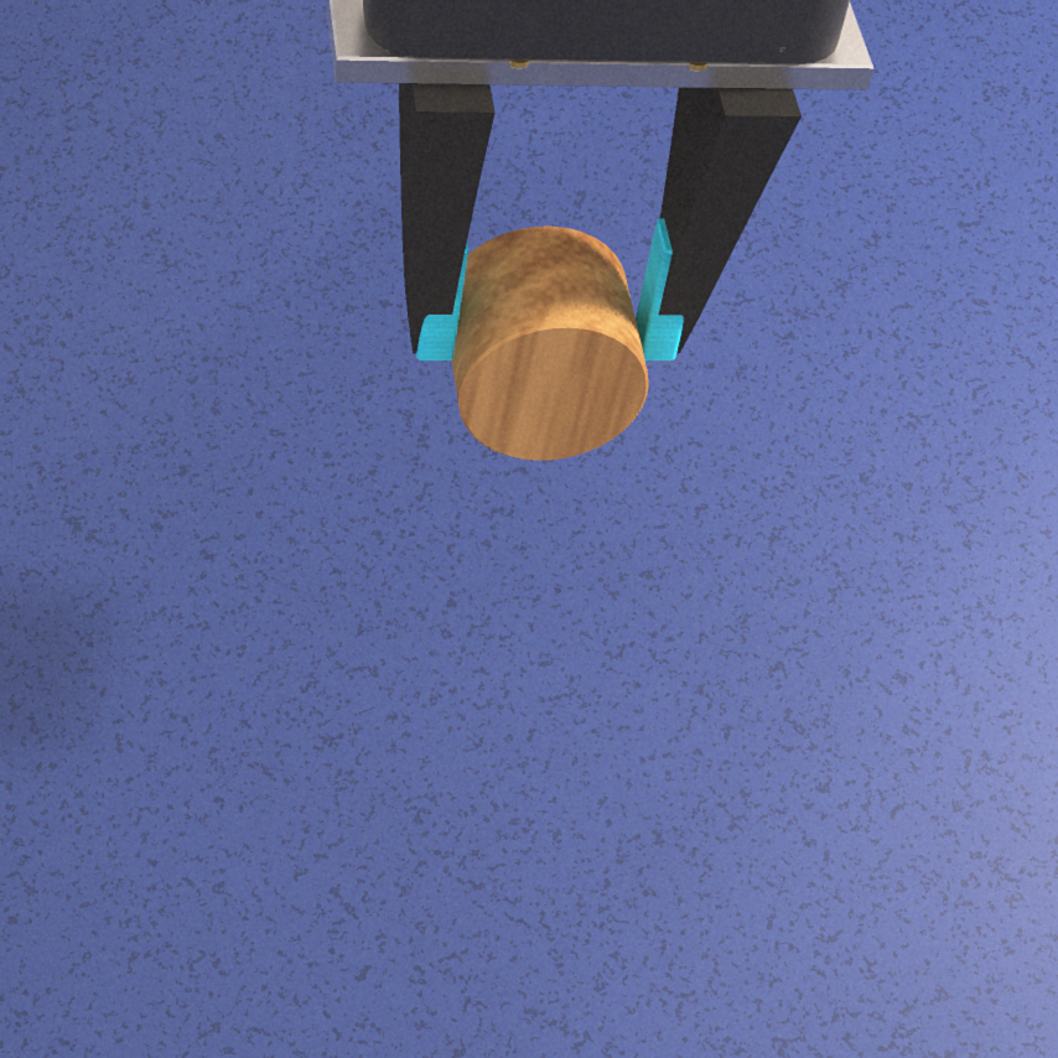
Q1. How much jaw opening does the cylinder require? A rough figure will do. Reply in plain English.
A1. Around 4cm, I'd say.

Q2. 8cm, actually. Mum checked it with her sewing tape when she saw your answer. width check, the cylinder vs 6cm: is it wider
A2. Yes.

